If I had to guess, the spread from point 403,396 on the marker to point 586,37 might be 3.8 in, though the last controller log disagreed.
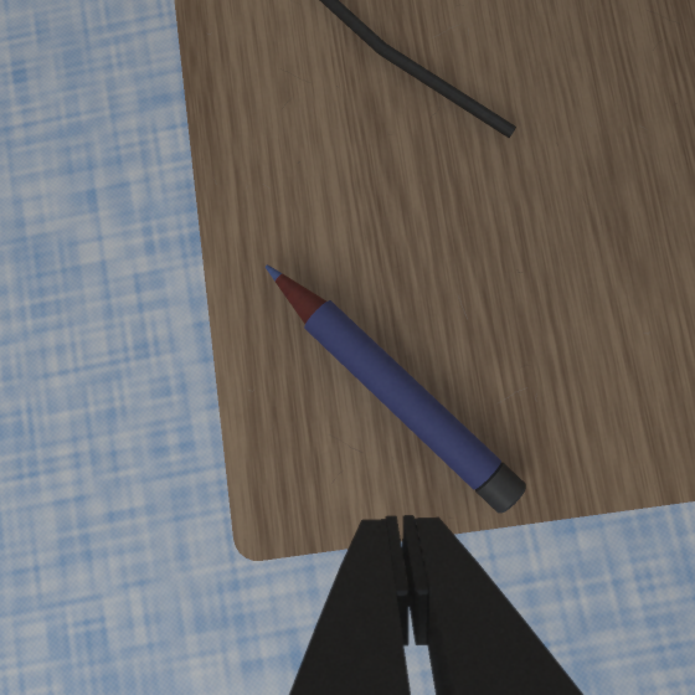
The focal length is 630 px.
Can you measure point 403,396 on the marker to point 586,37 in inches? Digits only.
6.6
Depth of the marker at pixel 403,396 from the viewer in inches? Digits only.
8.9
